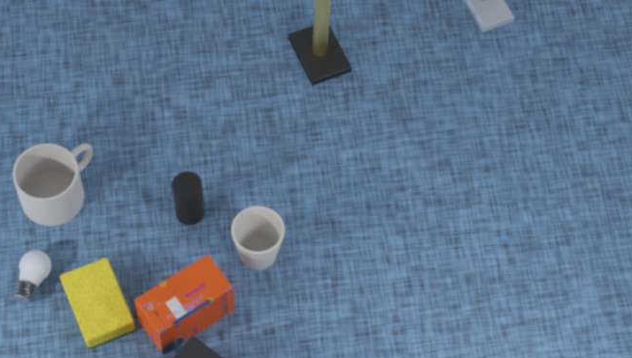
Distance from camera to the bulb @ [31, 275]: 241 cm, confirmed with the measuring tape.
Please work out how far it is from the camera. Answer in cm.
241 cm.
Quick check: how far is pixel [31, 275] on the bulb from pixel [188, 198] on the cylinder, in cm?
30 cm.
